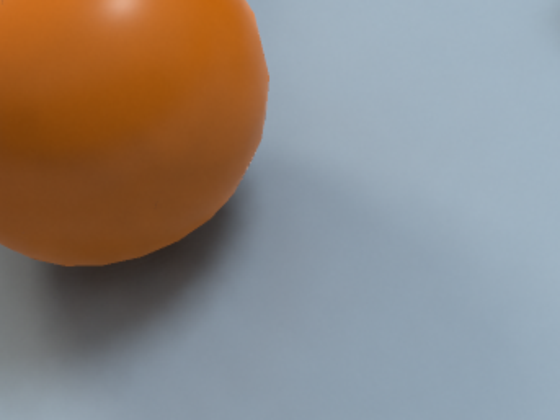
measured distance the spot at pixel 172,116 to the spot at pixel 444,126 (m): 0.08
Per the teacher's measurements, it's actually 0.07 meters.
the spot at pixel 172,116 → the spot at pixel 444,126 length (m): 0.07
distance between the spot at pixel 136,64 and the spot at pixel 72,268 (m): 0.058
